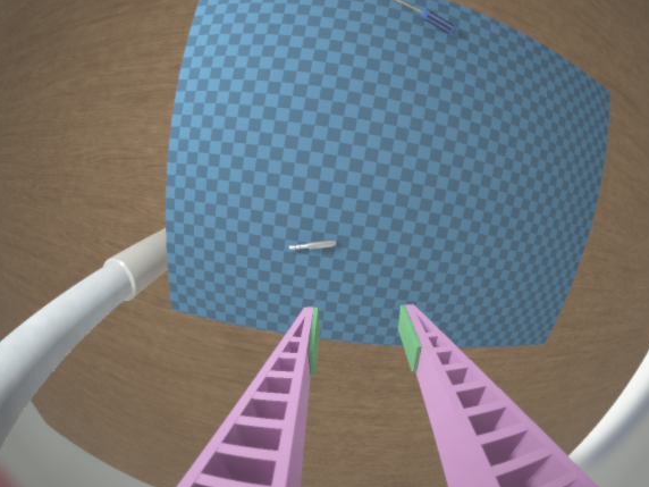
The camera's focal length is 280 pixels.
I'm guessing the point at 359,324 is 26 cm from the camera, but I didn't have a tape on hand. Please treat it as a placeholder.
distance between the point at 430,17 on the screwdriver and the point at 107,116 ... 152 cm
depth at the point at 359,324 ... 46 cm
